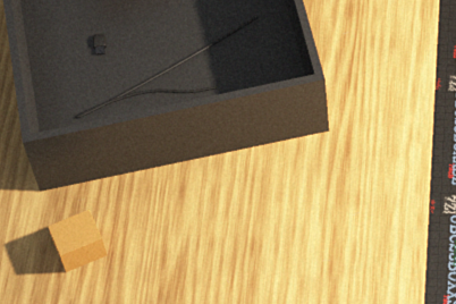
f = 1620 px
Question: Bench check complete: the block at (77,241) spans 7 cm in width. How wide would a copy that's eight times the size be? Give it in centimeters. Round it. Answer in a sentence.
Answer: Going by the figure you gave, it's 56 cm.

